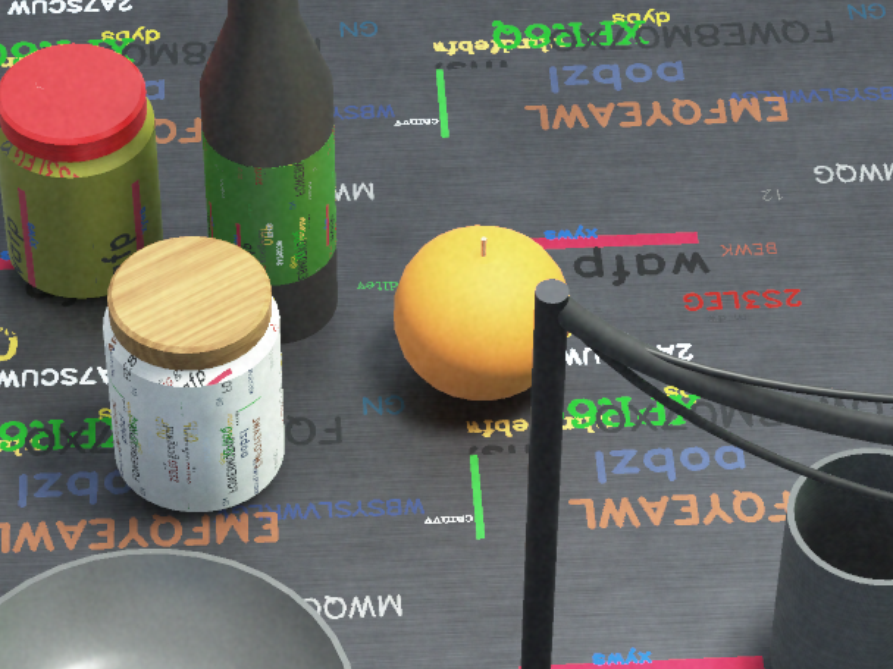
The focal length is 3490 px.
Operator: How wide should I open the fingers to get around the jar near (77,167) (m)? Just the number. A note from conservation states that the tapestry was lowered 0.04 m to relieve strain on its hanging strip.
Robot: 0.07
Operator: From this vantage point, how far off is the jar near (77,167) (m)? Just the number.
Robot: 1.6
